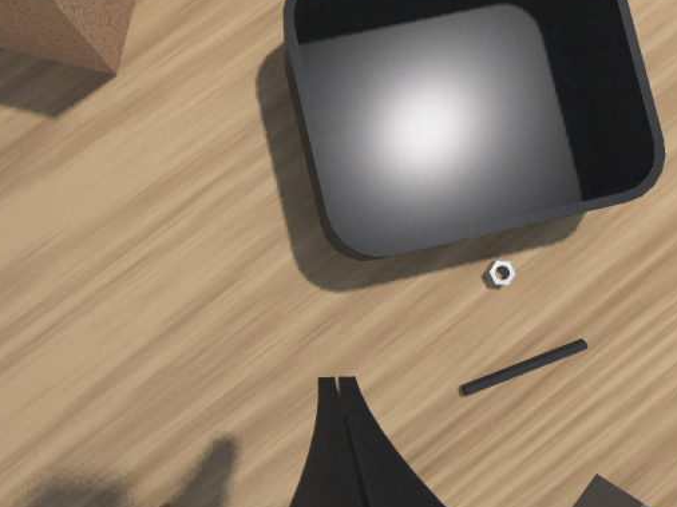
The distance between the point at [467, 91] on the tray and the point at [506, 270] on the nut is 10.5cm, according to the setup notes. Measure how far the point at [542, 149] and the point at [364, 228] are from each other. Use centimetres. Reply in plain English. 11.3cm
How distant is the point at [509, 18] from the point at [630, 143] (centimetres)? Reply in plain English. I get 9.9cm.
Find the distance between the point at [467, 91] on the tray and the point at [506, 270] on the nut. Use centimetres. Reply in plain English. It's 10.5cm.
